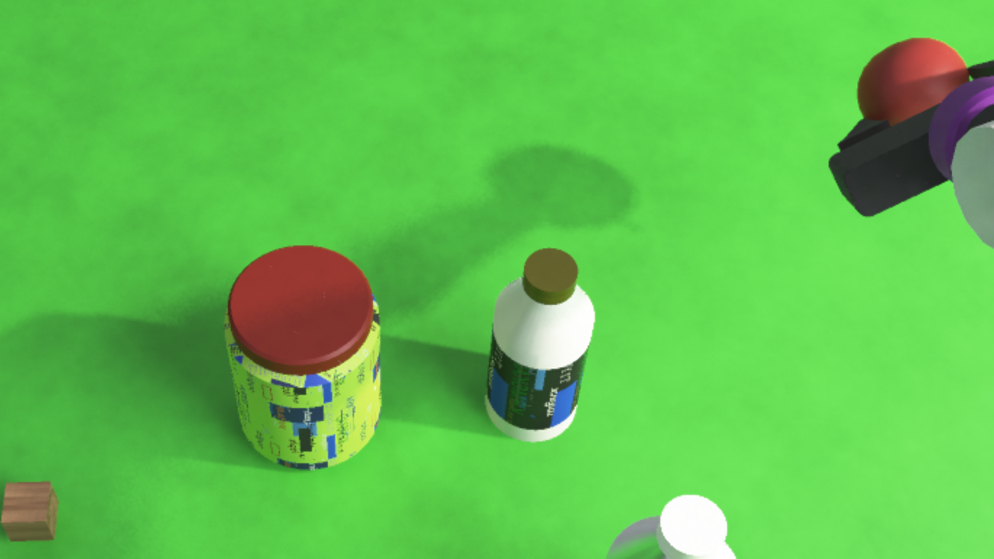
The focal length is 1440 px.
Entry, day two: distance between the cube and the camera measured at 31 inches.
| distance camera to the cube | 31 inches. |
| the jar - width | 3.1 inches. |
